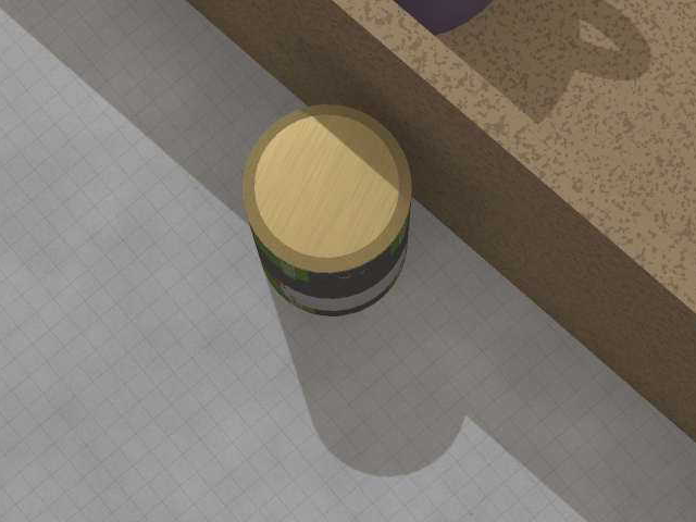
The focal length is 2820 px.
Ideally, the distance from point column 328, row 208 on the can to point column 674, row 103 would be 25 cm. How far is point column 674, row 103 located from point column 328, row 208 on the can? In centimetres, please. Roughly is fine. 19 cm
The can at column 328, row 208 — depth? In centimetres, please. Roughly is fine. 88 cm
